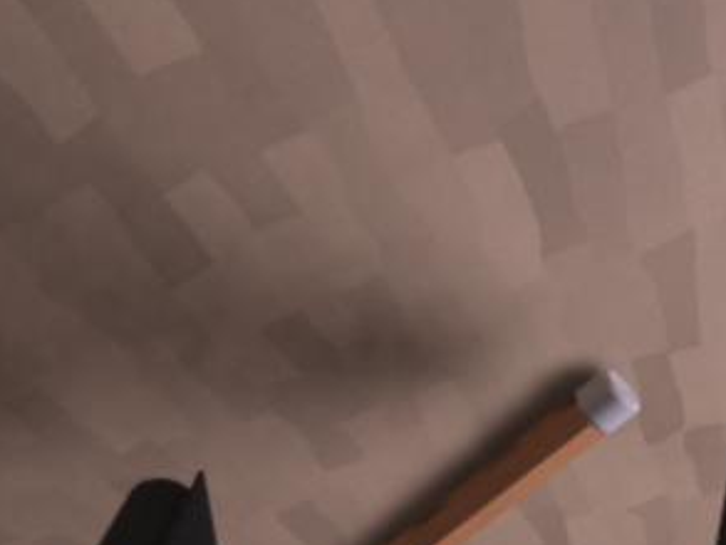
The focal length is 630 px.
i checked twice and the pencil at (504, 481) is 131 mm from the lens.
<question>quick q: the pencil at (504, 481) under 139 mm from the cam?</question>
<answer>Yes.</answer>
